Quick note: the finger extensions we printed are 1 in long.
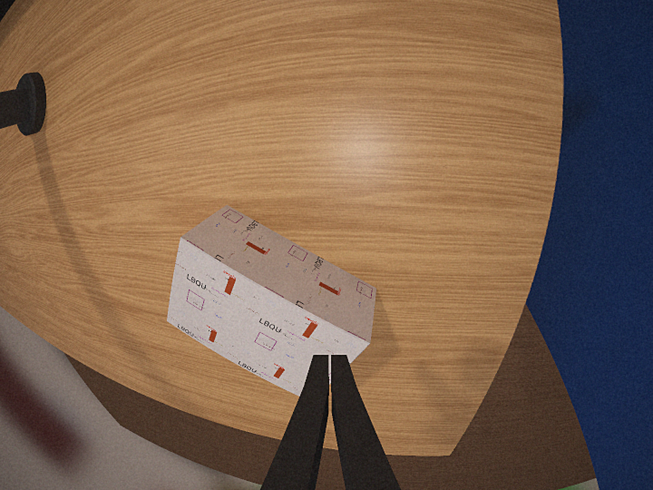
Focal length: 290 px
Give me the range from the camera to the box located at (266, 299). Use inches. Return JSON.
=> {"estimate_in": 7.3}
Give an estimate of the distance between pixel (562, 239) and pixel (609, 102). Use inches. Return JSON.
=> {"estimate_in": 12.7}
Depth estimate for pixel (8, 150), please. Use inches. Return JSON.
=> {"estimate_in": 11}
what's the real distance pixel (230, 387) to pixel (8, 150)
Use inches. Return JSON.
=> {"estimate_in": 22.6}
